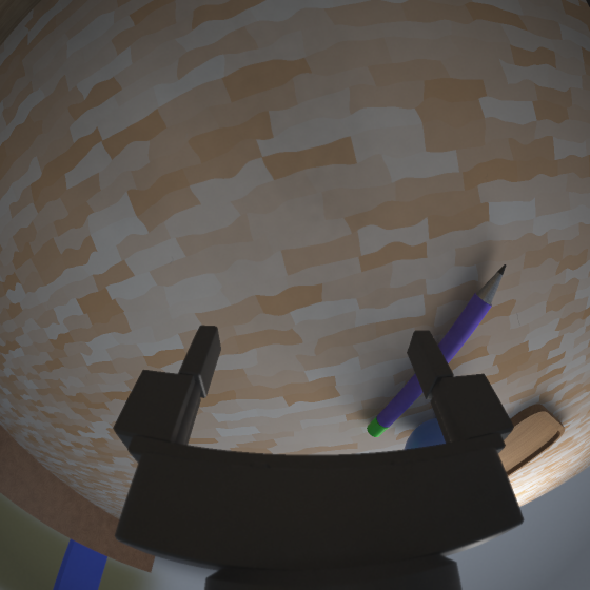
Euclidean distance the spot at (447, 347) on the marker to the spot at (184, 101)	18.4 centimetres
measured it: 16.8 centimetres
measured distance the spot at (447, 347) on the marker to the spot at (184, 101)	16.8 centimetres
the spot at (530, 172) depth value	9.3 centimetres
